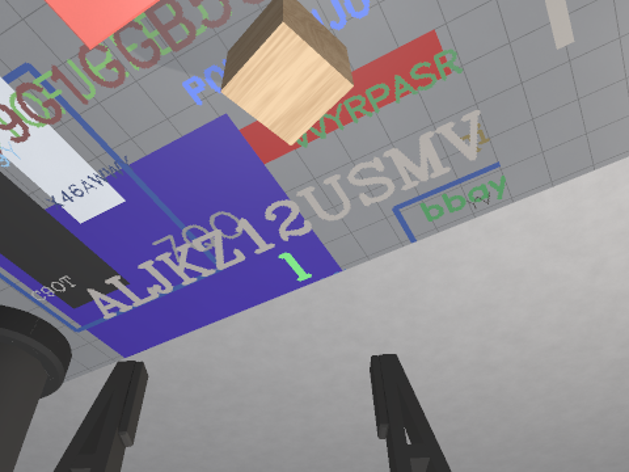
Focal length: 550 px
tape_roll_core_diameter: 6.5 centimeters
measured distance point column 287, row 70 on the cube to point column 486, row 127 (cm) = 11.9
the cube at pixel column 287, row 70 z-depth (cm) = 21.5
